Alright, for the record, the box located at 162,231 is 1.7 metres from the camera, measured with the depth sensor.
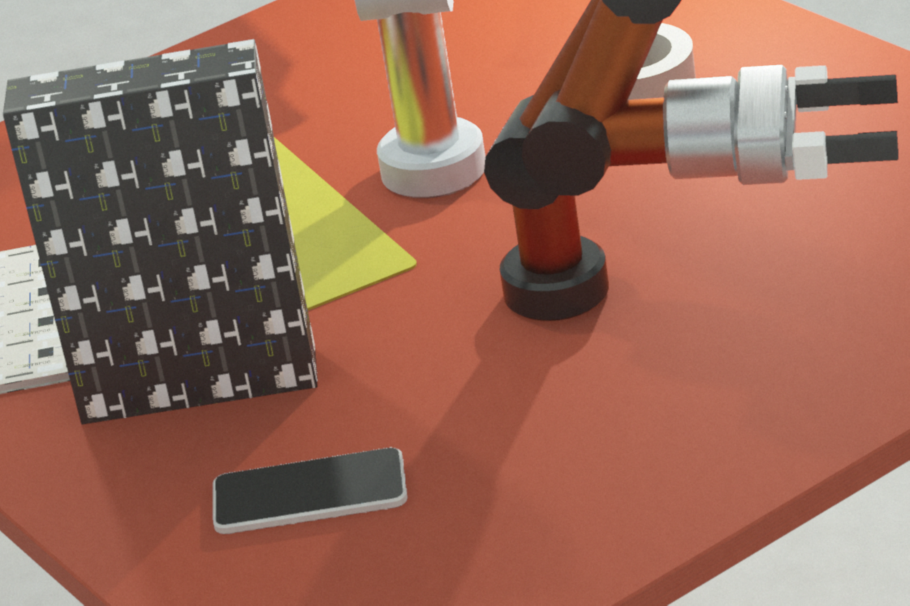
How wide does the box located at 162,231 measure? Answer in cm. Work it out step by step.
Distance from the camera ~ 170.0 cm (from the question)
Endpoints: (38, 257), (287, 209)
Apparent span = sqrt((287 - 38)**2 + (257 - 209)**2) = 254 px
Focal length ~ 2720 px
True span = distance from the camera * apparent span / focal length = 170.0 * 254 / 2720 = 15.9 cm
